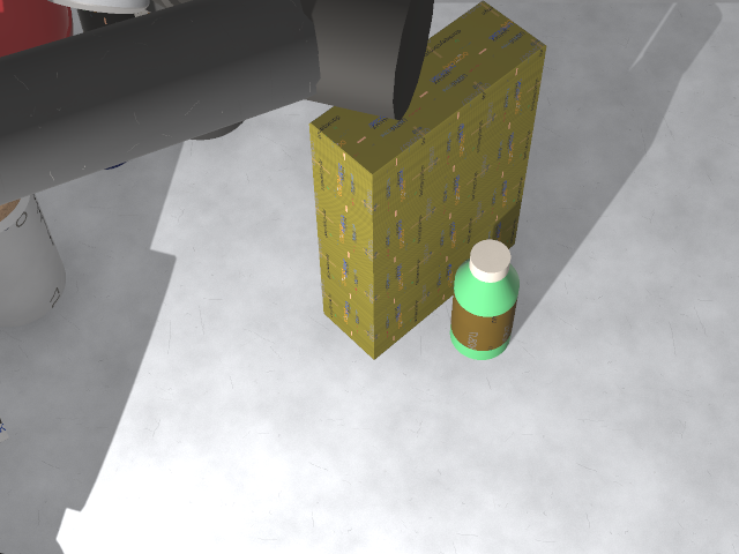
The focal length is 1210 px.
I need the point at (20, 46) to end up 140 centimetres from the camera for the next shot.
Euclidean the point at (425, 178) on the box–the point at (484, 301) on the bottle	12.5 centimetres
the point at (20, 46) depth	116.7 centimetres
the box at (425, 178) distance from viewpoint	83.7 centimetres
